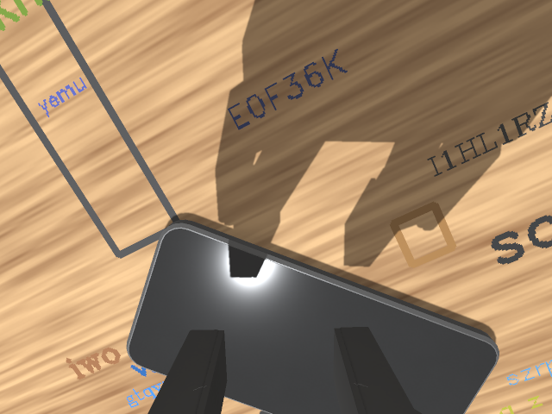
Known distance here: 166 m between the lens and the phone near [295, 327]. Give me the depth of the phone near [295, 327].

It looks closer to 166 mm, so I'd double-check that 166 m.

